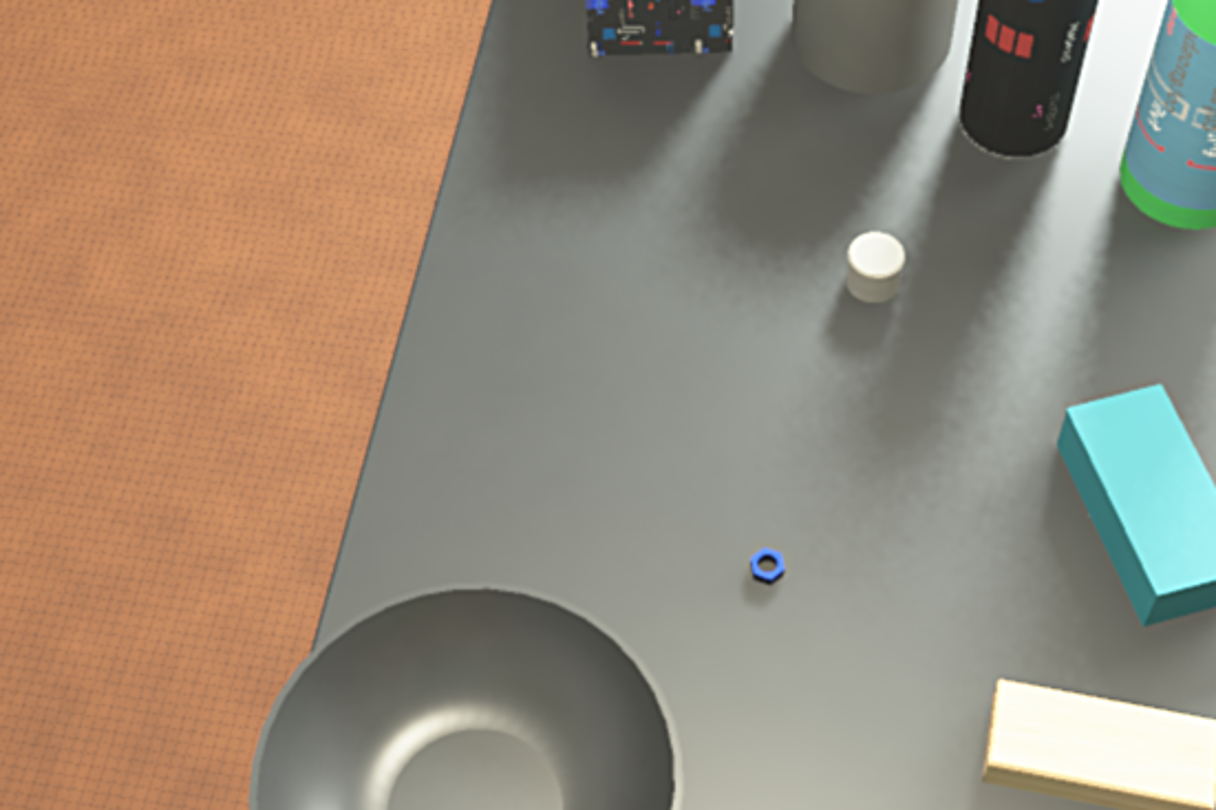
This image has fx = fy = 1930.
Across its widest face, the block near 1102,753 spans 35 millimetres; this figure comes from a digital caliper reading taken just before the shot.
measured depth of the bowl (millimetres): 680
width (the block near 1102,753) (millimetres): 35
